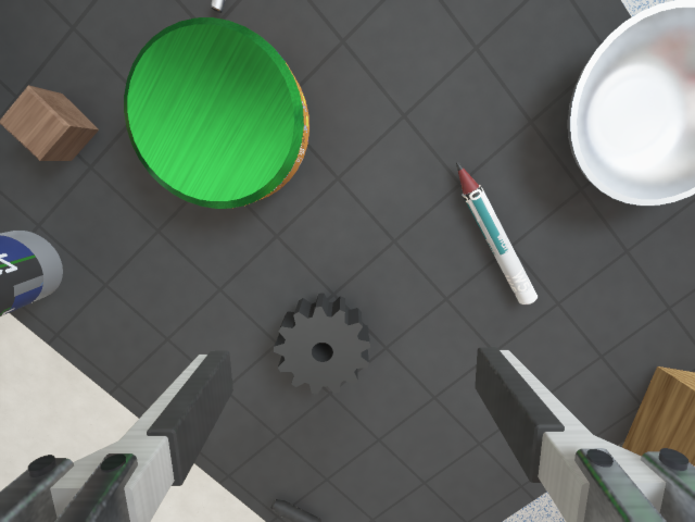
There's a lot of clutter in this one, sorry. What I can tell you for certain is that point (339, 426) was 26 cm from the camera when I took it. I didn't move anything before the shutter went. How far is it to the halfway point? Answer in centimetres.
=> It works out to 13 cm.
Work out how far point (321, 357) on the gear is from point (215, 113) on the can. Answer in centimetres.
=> 14.6 cm
